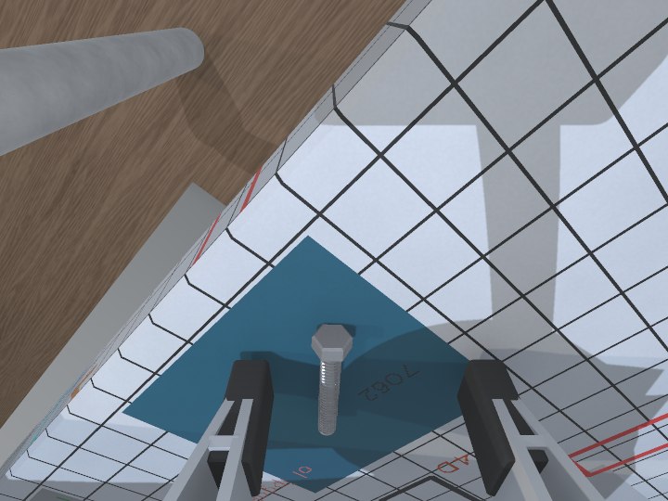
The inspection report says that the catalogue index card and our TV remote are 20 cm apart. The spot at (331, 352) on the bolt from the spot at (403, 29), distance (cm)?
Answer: 7.1
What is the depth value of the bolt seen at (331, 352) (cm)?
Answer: 9.2
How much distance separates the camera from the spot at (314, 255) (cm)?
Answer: 8.7
